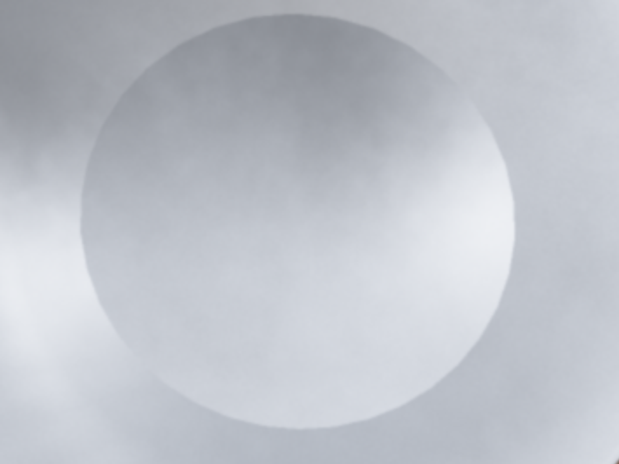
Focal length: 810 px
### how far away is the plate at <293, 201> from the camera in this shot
roughly 21.9 cm

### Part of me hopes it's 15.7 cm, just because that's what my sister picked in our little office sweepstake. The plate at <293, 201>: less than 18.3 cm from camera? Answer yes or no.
no

